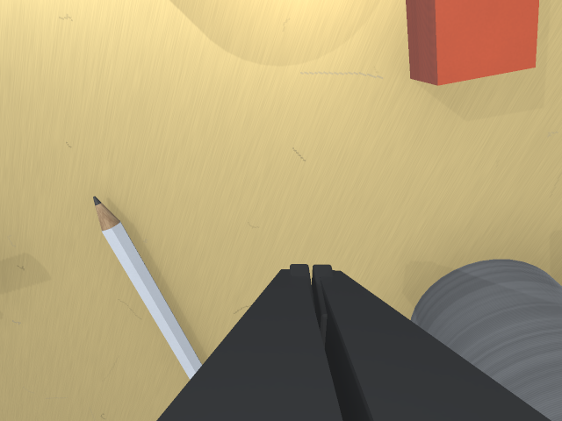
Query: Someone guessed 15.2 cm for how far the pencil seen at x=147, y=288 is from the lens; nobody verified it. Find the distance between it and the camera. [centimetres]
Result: 20 centimetres
